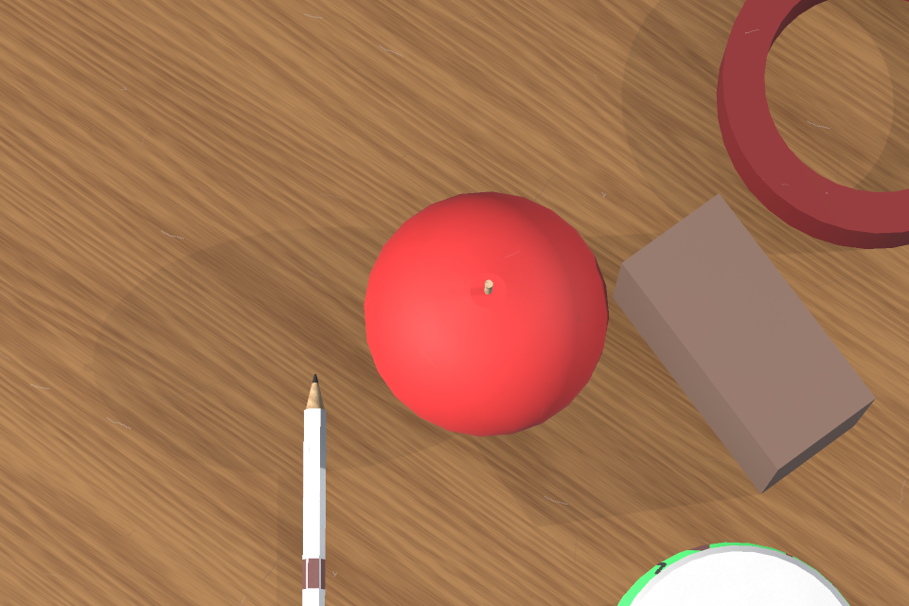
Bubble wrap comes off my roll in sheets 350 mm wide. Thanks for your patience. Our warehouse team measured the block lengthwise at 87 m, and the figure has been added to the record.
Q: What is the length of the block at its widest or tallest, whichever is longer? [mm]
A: 87 m can't be right. It looks like about 87 mm.
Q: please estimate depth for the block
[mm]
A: 1035 mm
